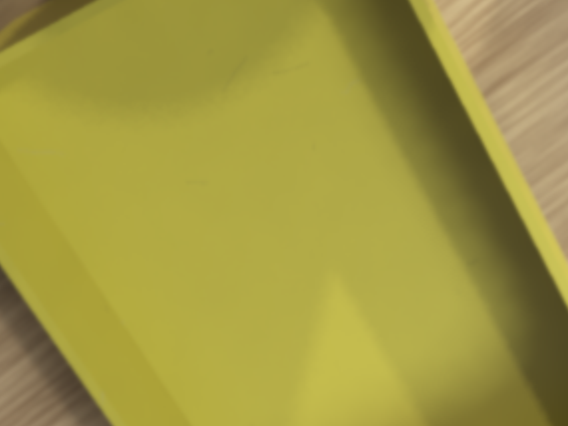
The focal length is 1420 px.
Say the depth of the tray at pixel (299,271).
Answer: Approx. 29.2 cm
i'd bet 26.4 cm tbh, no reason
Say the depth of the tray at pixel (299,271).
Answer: Approx. 29.2 cm
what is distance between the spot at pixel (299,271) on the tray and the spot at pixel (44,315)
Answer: Approx. 5.5 cm
